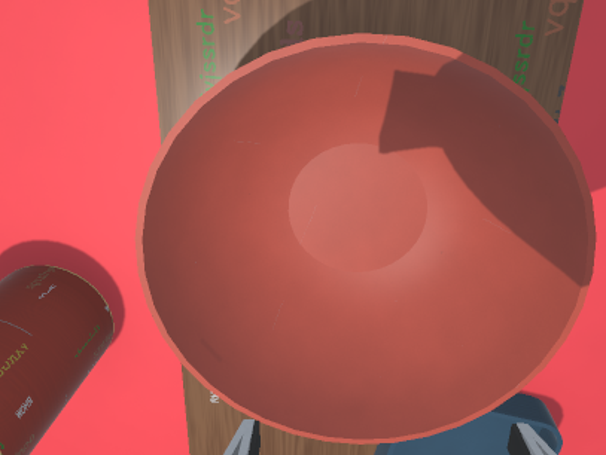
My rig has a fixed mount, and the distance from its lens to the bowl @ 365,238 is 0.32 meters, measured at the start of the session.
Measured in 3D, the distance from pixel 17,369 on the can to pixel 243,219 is 0.148 meters.
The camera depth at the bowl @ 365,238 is 0.32 meters.
